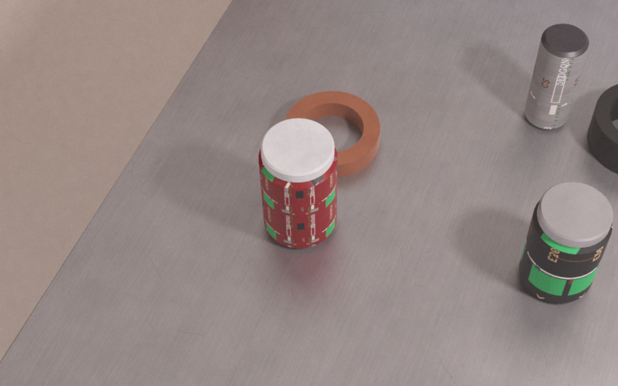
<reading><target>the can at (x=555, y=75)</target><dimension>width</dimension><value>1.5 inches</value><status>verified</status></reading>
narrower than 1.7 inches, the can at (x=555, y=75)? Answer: yes
